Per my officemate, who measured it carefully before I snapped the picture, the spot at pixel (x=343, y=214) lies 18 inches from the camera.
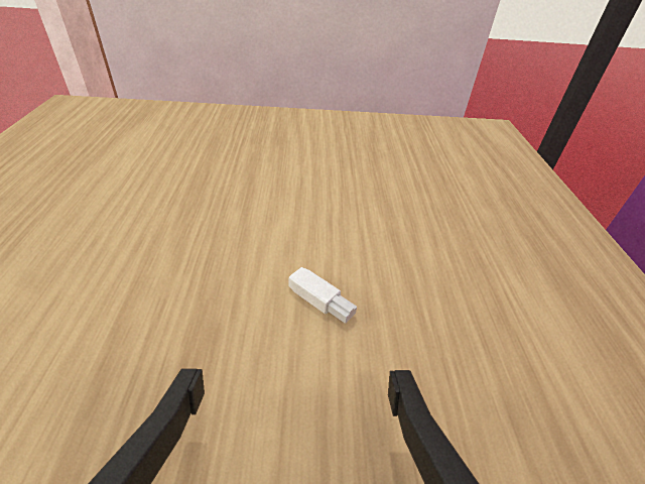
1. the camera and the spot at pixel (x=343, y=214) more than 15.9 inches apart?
yes
